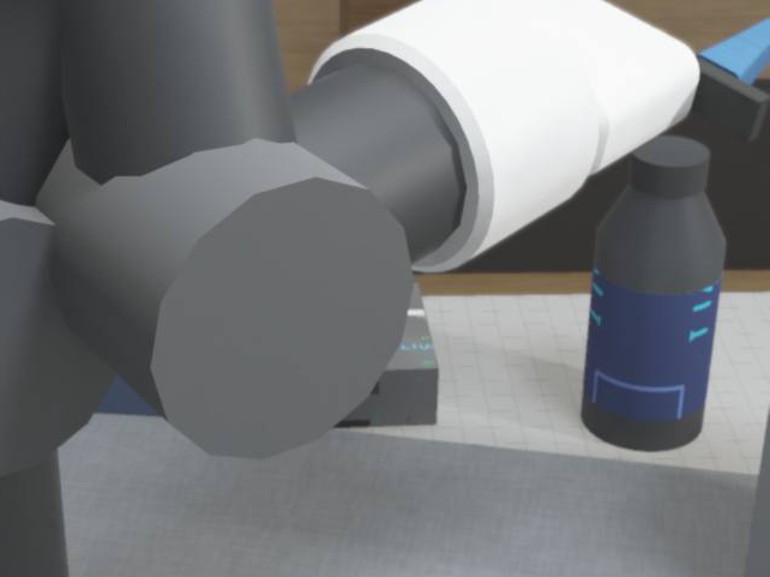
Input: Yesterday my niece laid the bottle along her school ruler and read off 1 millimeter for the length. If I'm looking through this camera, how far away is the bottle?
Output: 667 millimeters
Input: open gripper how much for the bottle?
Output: 50 millimeters
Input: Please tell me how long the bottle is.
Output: I think there's been a mix-up: it looks like 127 millimeters, not 1 millimeter.
